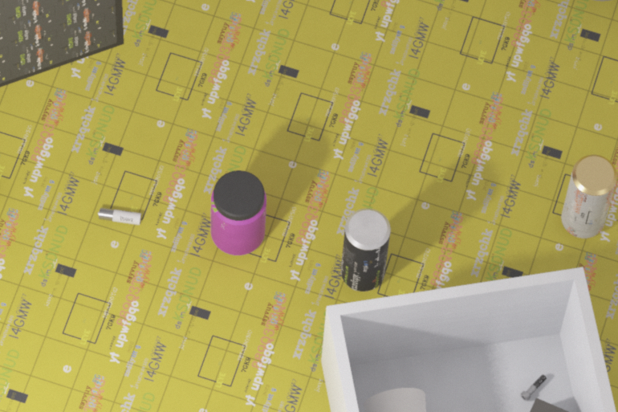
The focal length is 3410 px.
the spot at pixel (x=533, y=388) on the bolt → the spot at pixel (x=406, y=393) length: 0.6 ft
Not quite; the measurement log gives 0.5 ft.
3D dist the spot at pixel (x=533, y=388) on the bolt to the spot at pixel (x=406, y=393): 0.5 ft
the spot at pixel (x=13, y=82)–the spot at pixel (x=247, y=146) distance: 0.9 ft
